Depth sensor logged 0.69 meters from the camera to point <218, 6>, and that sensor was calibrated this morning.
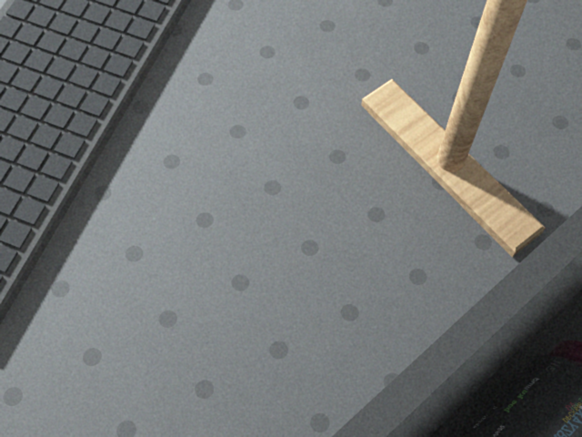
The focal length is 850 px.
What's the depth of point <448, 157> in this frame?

0.59 meters

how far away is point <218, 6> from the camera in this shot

0.69 meters

